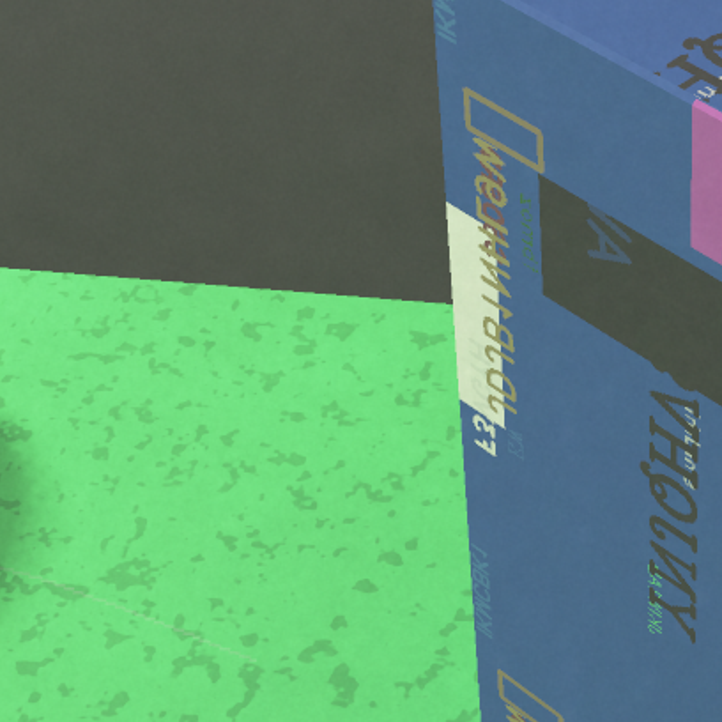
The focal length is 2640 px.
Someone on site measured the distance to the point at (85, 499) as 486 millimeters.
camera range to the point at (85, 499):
486 millimeters.
